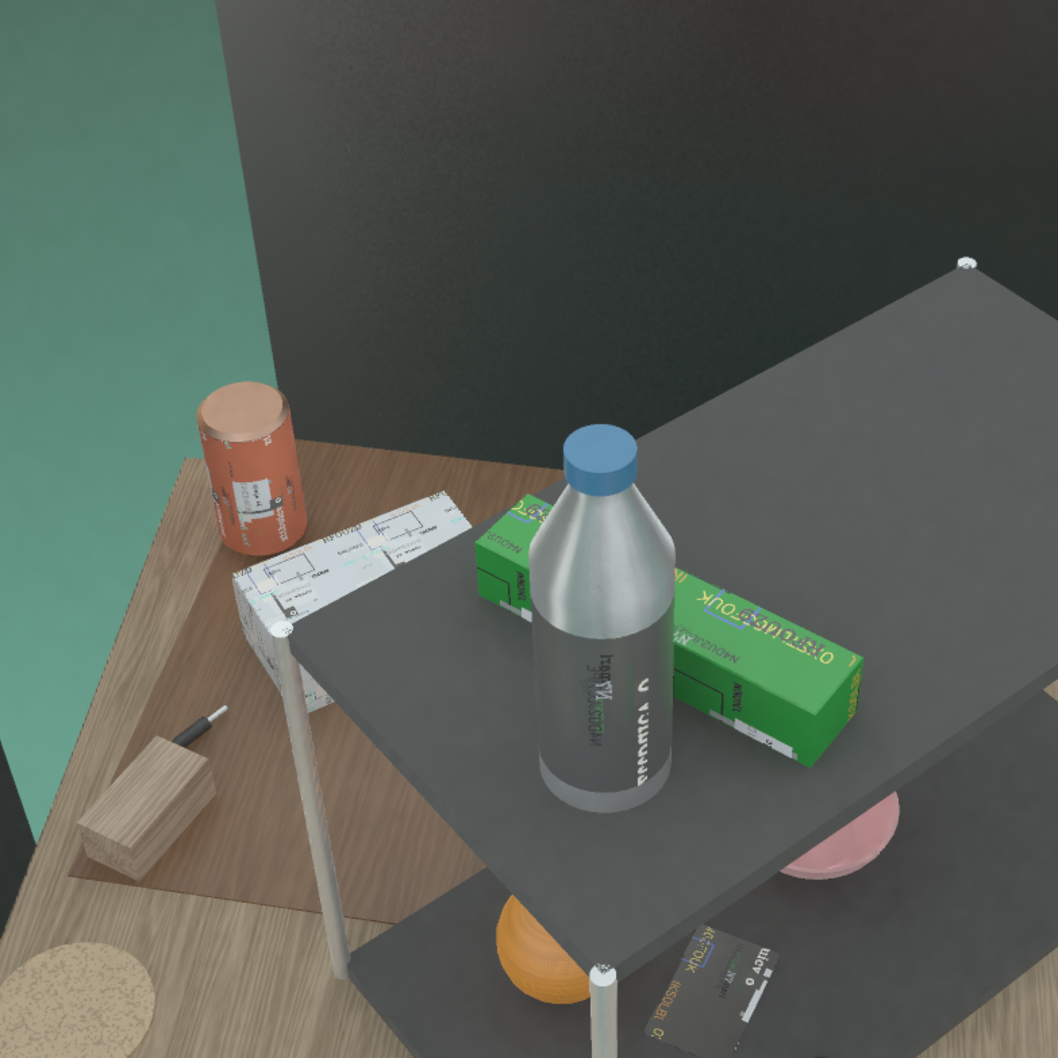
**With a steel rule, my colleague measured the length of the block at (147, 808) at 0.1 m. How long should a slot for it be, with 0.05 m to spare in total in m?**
0.15

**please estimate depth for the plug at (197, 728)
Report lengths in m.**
1.494

